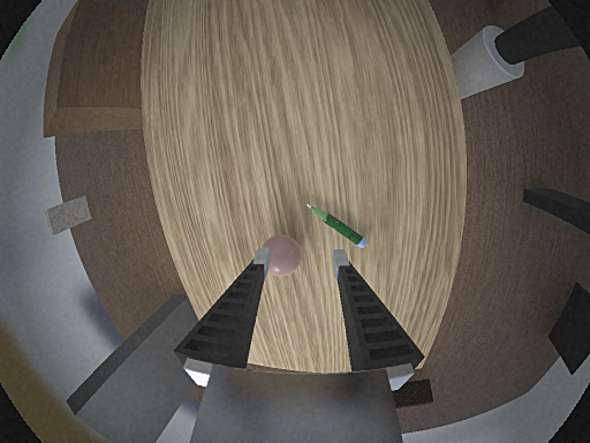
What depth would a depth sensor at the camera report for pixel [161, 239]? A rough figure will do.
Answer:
about 150cm
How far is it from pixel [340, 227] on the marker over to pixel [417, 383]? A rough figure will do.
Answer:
about 230cm
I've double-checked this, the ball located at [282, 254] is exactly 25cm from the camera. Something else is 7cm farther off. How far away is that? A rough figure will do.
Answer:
32cm
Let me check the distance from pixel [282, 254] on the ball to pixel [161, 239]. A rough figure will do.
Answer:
about 164cm
